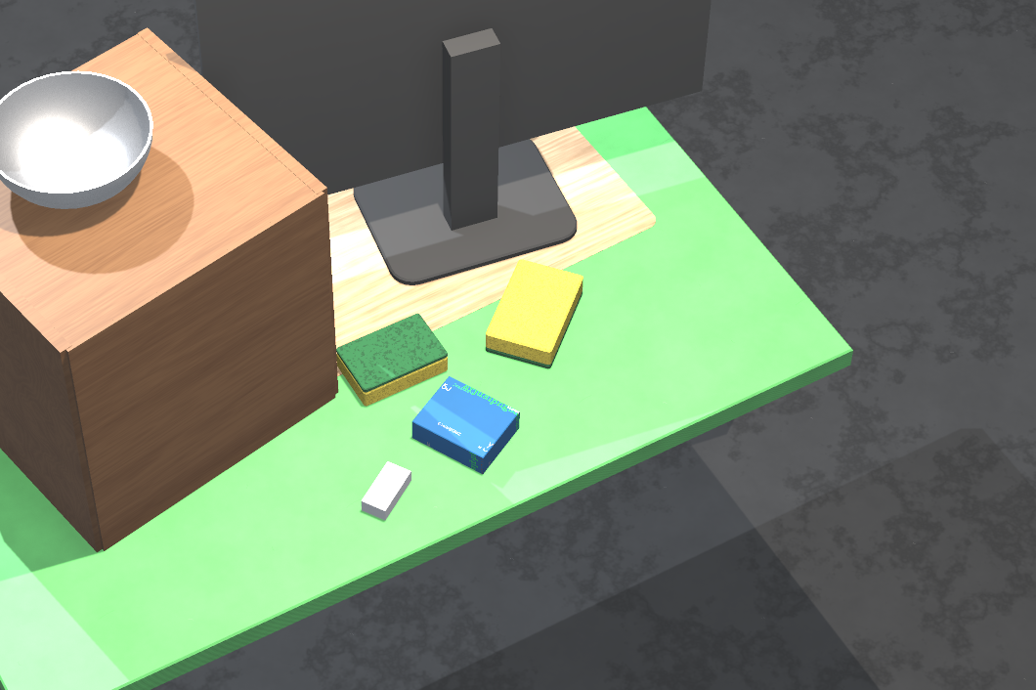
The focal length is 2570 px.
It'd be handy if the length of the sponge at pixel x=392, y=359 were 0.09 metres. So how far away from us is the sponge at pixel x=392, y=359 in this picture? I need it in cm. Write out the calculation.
Physical size ≈ 10.6 cm
Endpoints: (346, 379), (437, 339)
Apparent size = √((437 - 346)² + (379 - 339)²) = 99 px
Depth = focal length × physical size / apparent size = 2570 × 10.6 / 99 = 275.2 cm
